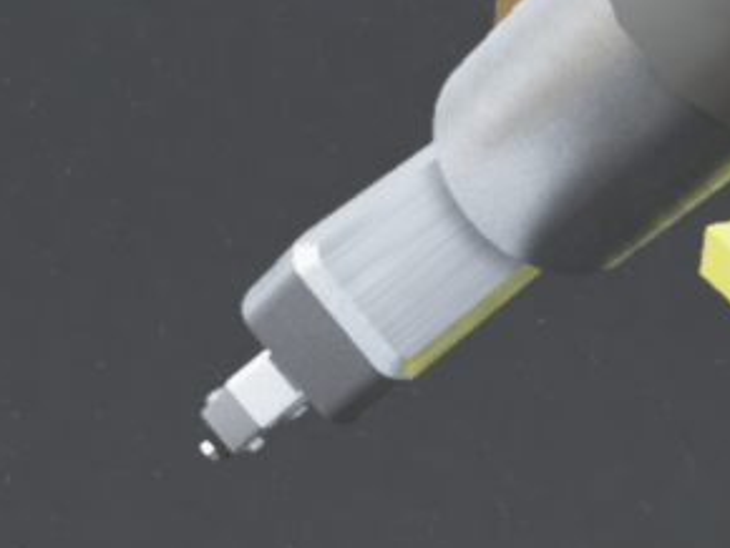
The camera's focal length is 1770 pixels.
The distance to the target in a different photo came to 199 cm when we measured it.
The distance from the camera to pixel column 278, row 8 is 279 cm.
